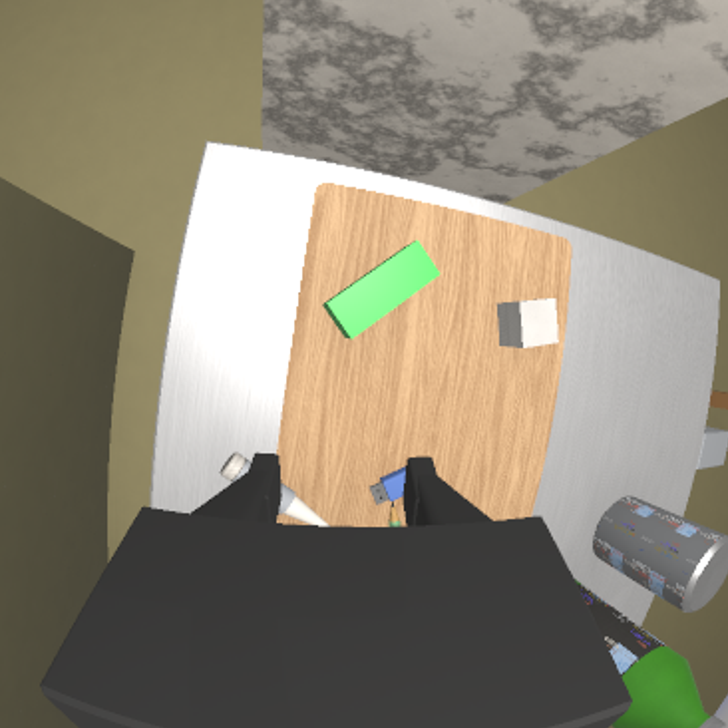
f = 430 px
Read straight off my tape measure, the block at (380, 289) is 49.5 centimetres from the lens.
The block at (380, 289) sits 49.5 centimetres from the camera.
